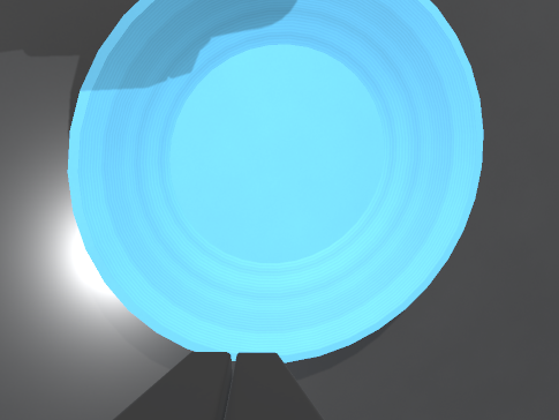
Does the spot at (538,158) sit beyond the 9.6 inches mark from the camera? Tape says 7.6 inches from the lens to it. no
